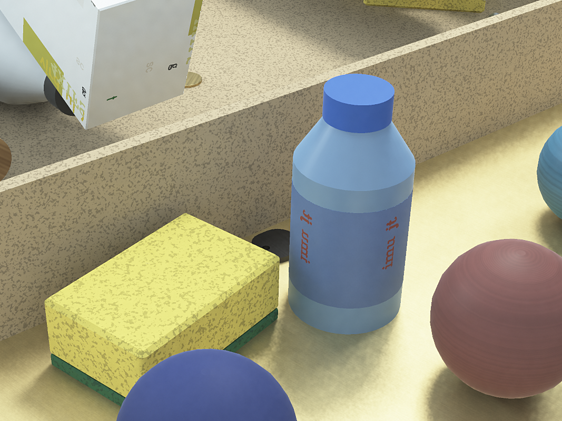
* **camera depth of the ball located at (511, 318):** 0.419 m
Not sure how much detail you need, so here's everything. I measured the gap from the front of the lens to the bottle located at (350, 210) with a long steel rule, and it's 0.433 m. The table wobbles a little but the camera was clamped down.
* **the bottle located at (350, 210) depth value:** 0.433 m
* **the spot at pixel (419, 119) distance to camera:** 0.576 m
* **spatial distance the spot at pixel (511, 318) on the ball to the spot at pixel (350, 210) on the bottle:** 0.078 m
